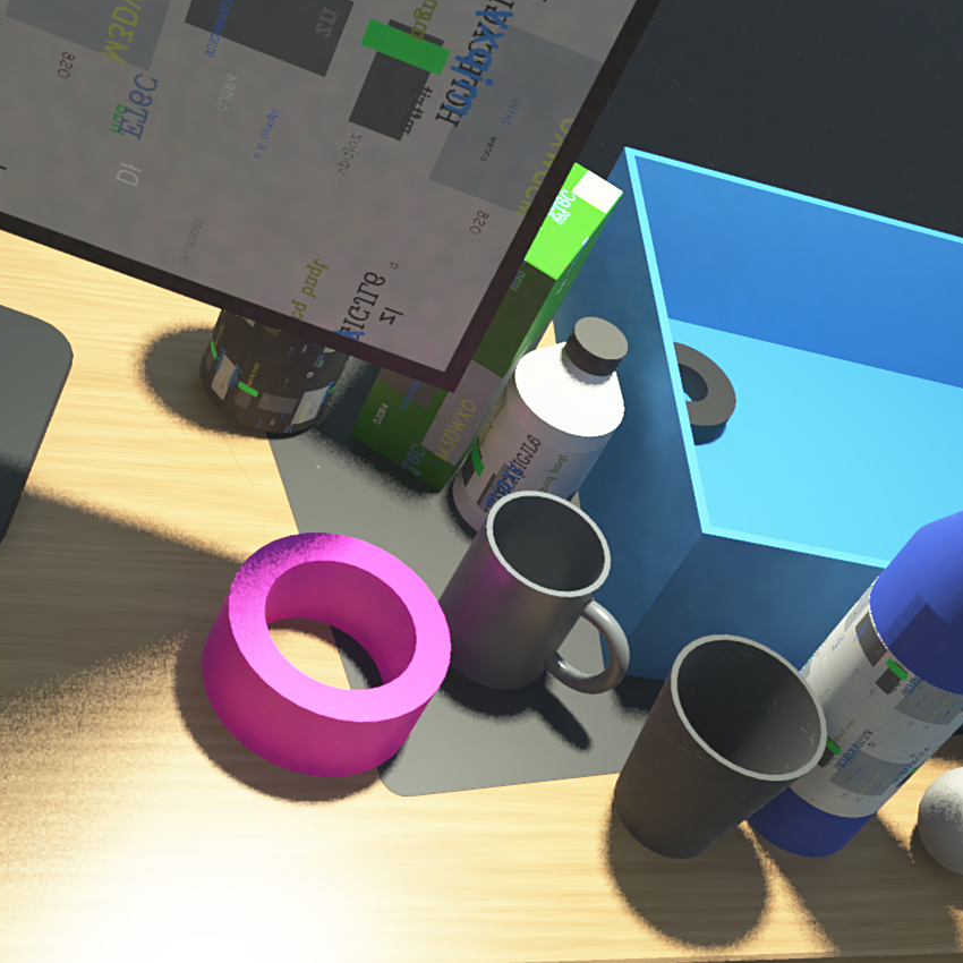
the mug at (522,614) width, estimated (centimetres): 8.5
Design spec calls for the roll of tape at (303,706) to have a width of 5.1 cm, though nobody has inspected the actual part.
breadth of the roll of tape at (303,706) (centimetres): 10.6
